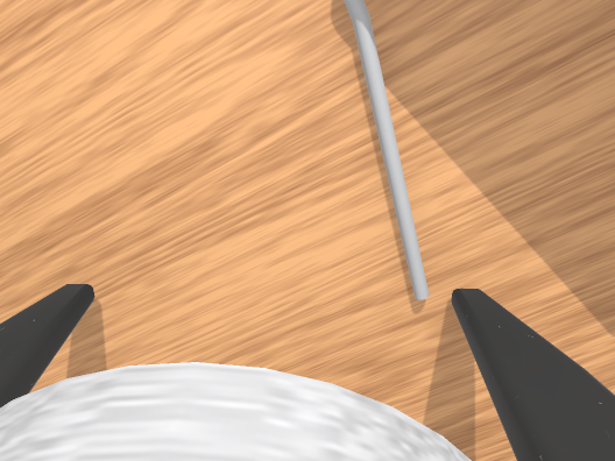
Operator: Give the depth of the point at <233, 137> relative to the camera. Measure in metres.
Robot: approximately 0.108 metres
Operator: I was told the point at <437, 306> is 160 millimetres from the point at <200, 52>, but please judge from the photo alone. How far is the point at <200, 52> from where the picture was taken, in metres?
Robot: approximately 0.101 metres
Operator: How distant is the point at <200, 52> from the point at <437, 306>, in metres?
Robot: approximately 0.076 metres
